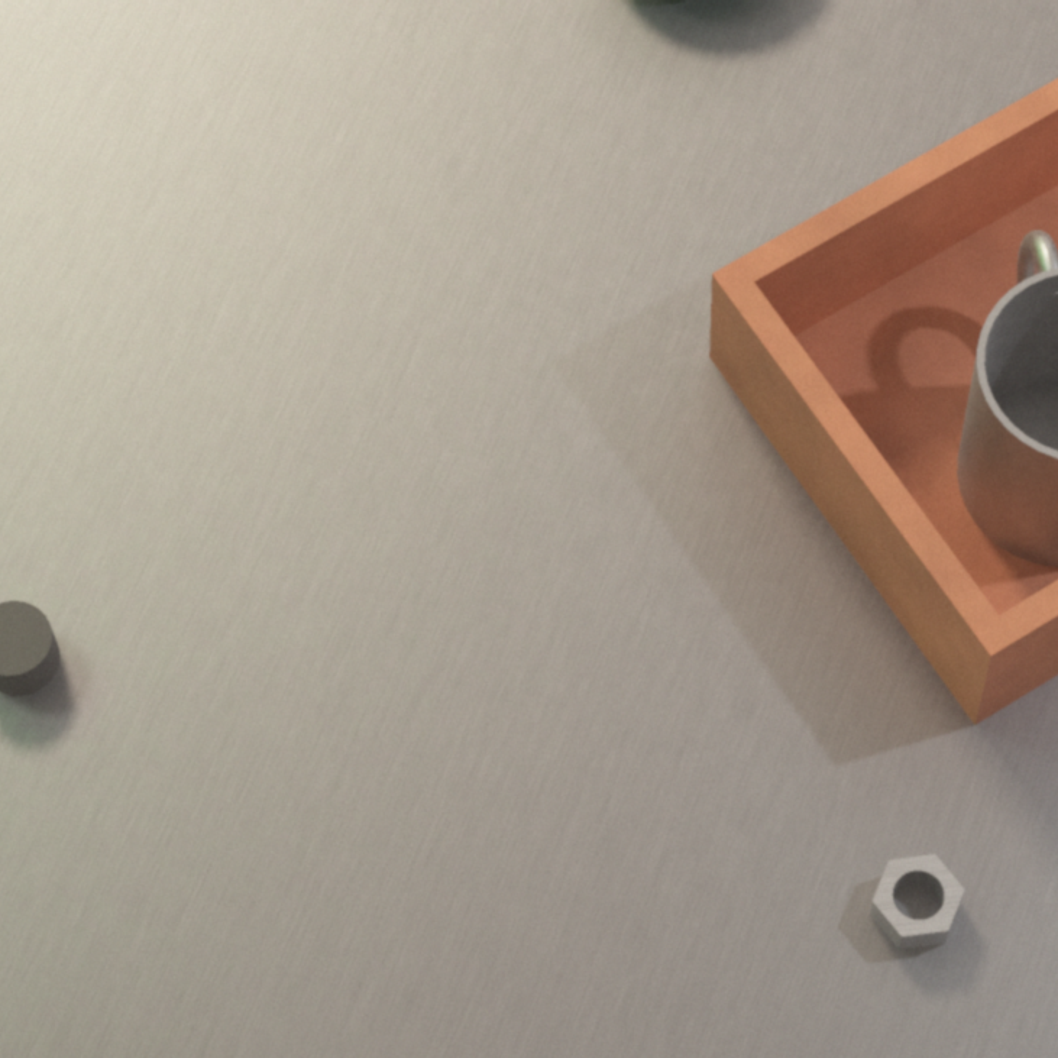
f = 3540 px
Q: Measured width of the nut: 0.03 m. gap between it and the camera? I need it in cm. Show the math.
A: True span ≈ 3.0 cm (your figure)
Endpoints: (879, 886), (955, 916)
Span in the image = √((955 - 879)² + (916 - 886)²) = 82 px
Depth = focal length · true span / span in the image = 3540 · 3.0 / 82 = 129.5 cm
